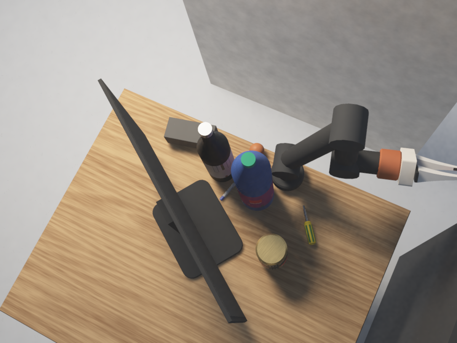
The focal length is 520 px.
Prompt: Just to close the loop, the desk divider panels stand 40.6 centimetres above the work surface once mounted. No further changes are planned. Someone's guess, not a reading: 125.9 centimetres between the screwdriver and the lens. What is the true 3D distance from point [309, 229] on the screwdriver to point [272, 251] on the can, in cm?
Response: 14.4

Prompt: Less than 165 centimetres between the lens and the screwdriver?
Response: yes

